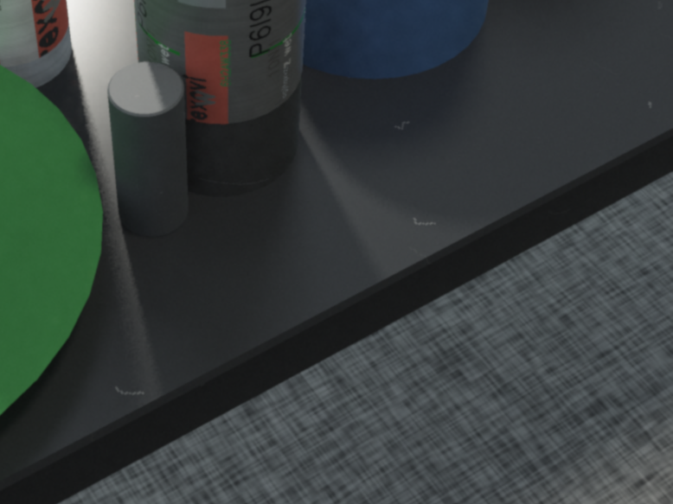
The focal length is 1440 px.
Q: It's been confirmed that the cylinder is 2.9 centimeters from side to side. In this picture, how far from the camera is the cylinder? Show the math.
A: Real size ≈ 2.9 cm (given)
Edges: (112, 150), (185, 147)
Size in pixels = sqrt((185 - 112)^2 + (150 - 147)^2) = 73 px
Depth = focal length * real size / size in pixels = 1440 * 2.9 / 73 = 57.2 cm
